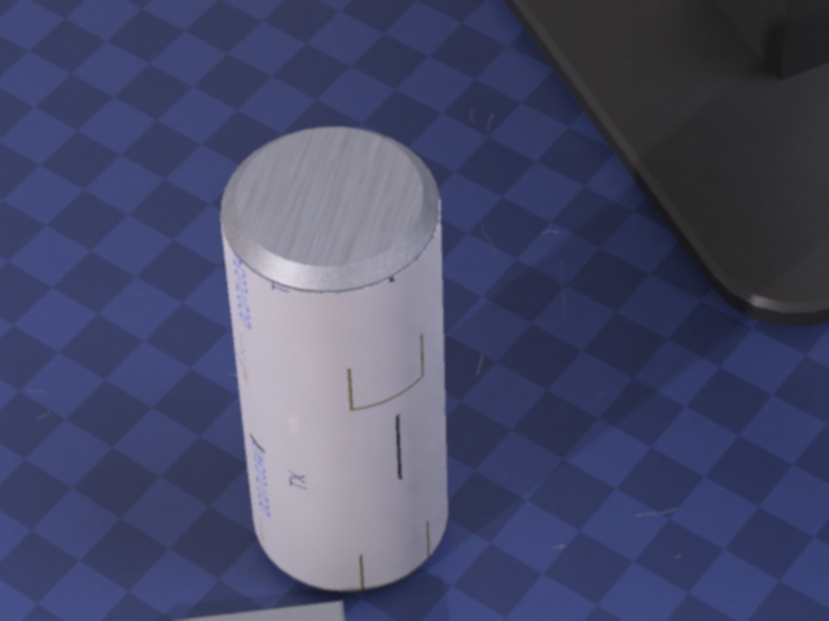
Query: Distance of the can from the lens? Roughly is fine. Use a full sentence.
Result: The range from the camera to the can is 73 centimetres.
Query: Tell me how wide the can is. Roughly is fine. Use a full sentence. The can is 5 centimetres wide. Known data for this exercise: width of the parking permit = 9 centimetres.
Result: In reality, the can is 5 centimetres wide.
